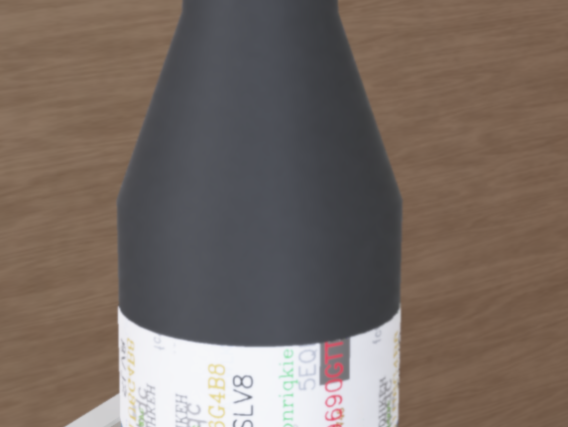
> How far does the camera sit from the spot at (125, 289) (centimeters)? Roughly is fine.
36 cm
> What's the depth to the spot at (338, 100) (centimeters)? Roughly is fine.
35 cm
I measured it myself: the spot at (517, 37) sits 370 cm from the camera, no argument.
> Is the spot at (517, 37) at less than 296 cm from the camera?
no
